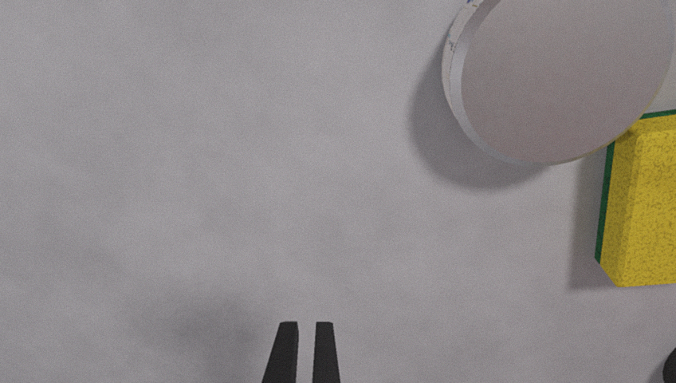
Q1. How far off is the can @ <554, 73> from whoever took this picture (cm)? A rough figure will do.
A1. approx. 16 cm

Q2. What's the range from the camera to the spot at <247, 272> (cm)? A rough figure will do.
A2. approx. 27 cm

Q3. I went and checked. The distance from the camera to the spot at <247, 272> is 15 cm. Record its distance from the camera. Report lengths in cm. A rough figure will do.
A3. 15 cm

